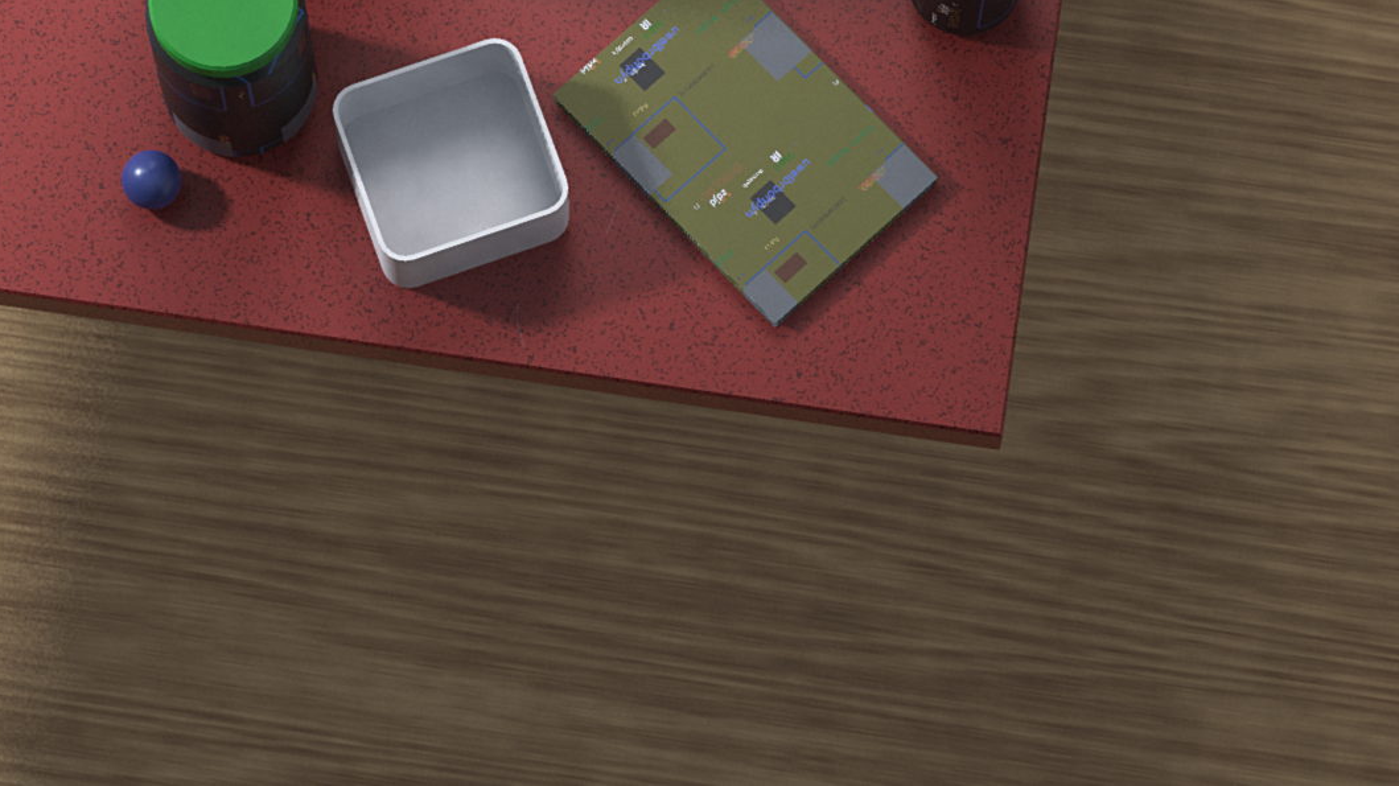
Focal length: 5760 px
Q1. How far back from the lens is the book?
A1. 3.26 m.

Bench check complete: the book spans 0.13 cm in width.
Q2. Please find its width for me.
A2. That 0.13 cm doesn't fit this picture. I'd estimate 0.13 m.

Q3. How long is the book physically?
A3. 0.18 m.

